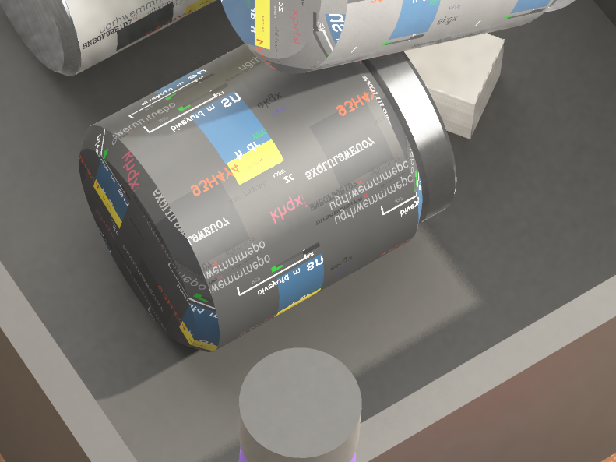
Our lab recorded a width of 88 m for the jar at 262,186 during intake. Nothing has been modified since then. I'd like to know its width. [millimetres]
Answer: It looks closer to 88 mm, so I'd double-check that 88 m.
